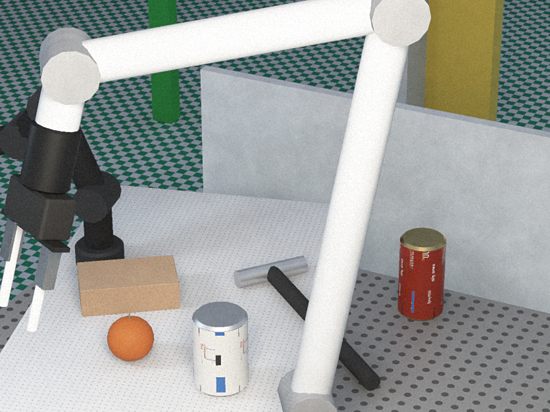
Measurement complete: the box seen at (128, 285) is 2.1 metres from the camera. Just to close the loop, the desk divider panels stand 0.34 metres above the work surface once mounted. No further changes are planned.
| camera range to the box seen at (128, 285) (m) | 2.1 |
